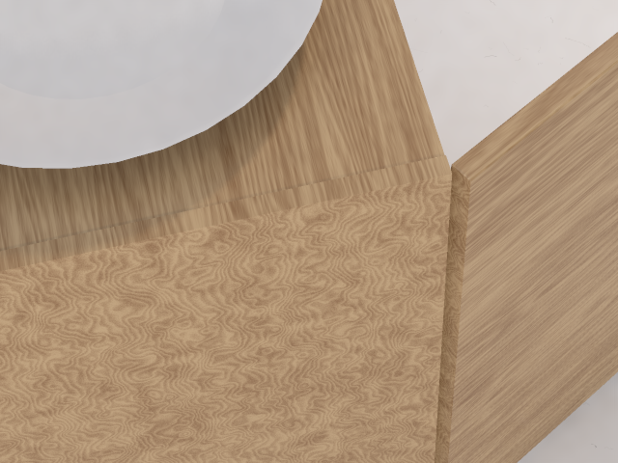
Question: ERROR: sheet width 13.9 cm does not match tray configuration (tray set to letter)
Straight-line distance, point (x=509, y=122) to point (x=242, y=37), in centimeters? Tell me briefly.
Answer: The vector from point (x=509, y=122) to point (x=242, y=37) has a length of 14.7cm.

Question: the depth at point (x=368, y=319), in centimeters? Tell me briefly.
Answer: Point (x=368, y=319) is at a depth of 87.5cm.

